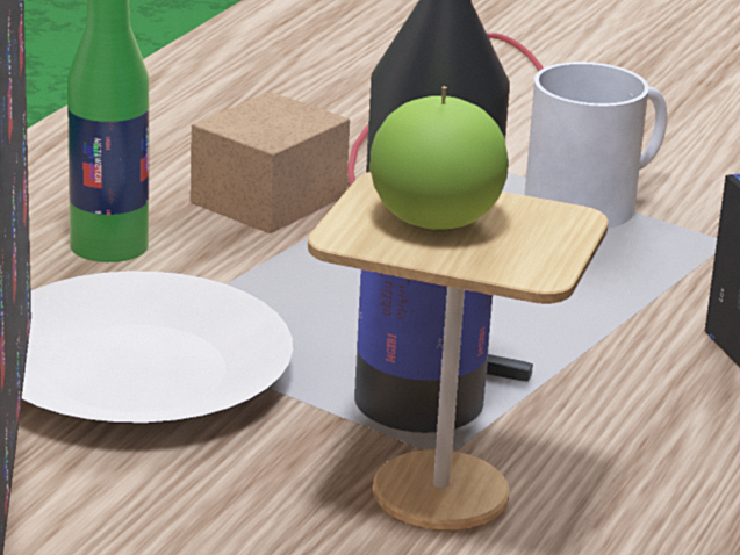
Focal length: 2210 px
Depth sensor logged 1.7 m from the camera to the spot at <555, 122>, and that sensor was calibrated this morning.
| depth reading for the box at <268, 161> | 1.7 m. |
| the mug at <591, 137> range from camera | 1.7 m. |
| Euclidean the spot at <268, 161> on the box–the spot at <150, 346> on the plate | 0.2 m. |
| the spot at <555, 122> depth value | 1.7 m. |
